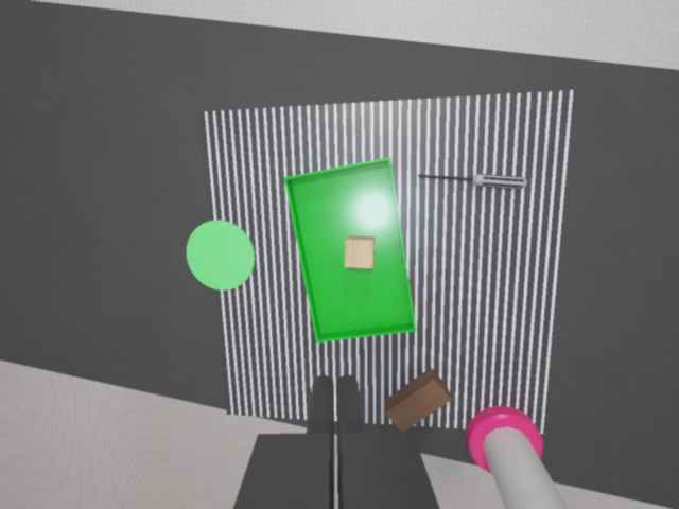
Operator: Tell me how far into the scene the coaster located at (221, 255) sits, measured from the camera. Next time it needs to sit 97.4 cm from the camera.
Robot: 46.3 cm
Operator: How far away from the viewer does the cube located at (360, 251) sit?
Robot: 40.6 cm
